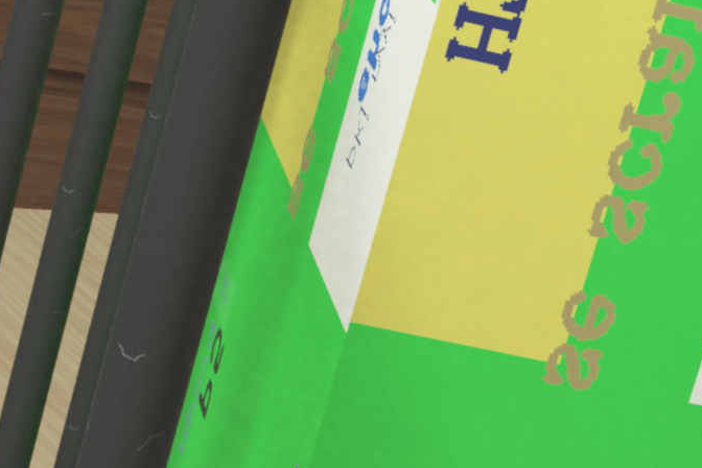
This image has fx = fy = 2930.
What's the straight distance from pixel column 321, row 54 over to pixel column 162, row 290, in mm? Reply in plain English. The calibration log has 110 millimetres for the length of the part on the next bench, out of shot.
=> Just about 212 millimetres.
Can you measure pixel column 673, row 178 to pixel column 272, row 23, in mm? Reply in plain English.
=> Around 172 millimetres.
